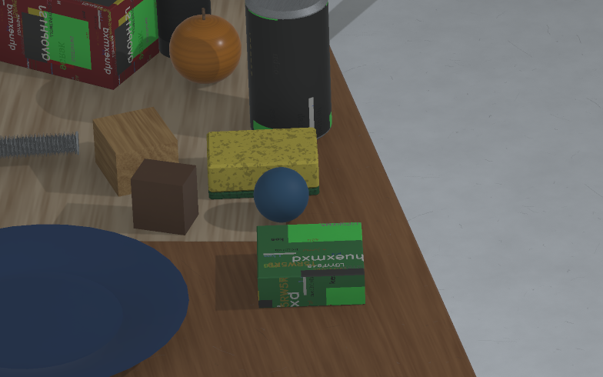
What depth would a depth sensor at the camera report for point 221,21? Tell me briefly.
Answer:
Relative to the camera, point 221,21 sits at a depth of 3.02 metres.
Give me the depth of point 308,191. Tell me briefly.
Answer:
The distance between the lens and point 308,191 is 2.83 metres.
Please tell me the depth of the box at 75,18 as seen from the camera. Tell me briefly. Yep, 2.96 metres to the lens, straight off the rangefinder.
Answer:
Along the camera's viewing axis, the box at 75,18 is 2.96 metres out.
